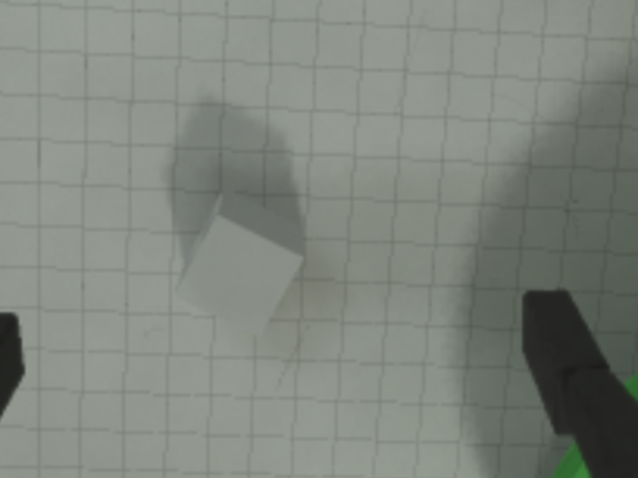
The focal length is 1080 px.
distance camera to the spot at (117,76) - 280 millimetres.
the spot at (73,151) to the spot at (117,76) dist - 24 millimetres.
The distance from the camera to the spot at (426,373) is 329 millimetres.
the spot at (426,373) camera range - 329 millimetres.
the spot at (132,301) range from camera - 320 millimetres.
